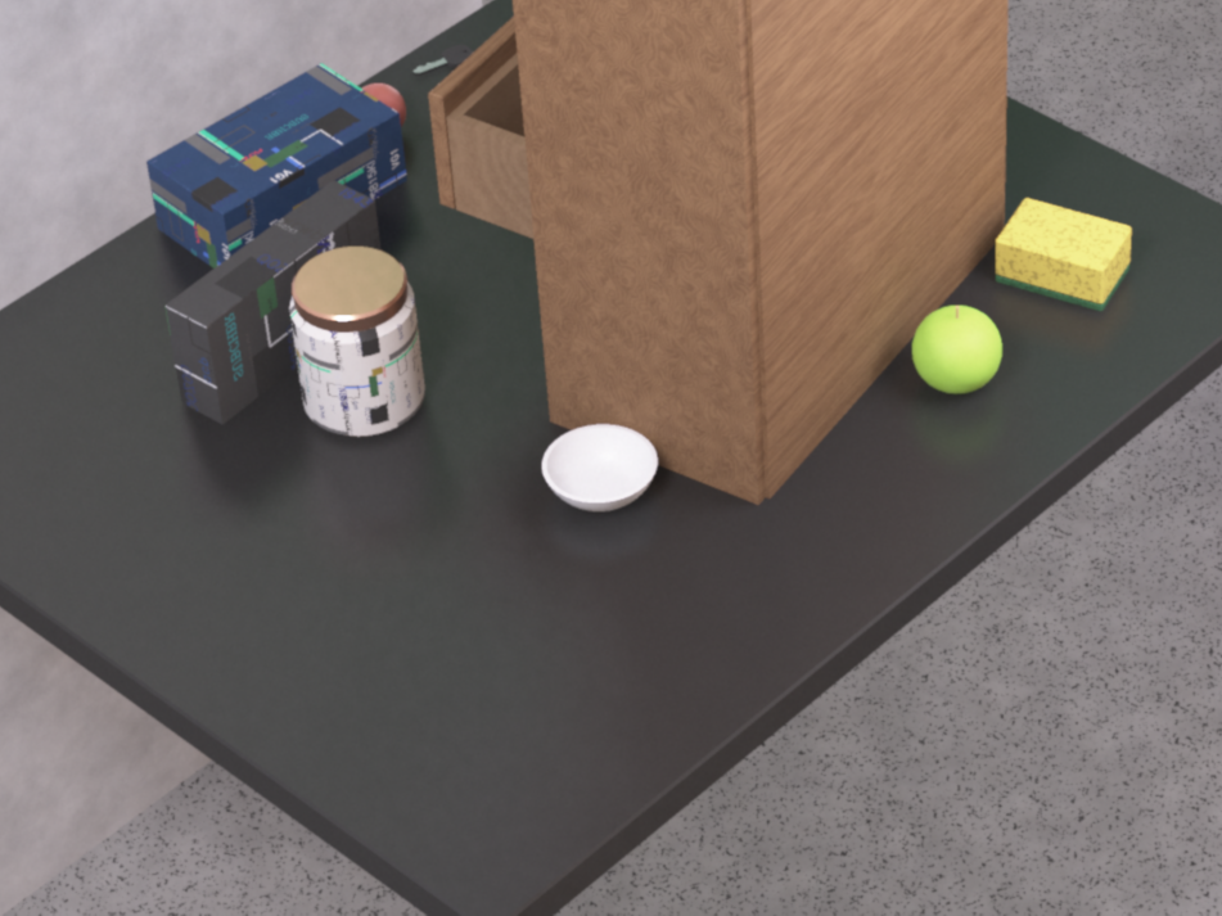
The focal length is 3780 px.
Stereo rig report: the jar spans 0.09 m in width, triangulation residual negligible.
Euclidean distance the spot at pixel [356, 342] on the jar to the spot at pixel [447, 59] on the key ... 0.48 m
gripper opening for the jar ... 0.09 m
